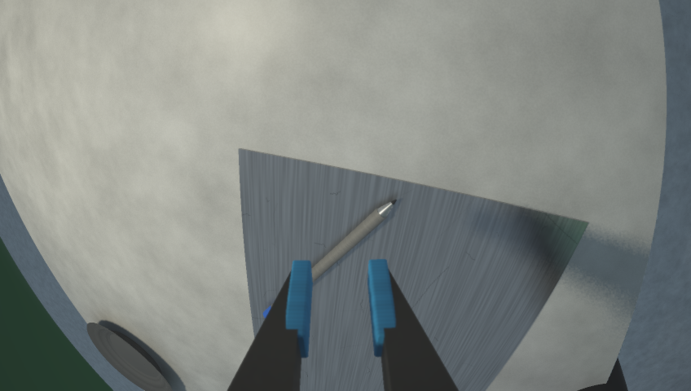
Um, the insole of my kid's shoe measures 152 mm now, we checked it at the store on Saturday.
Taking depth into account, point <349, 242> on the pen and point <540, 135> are 117 mm apart.
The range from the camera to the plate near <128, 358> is 413 mm.
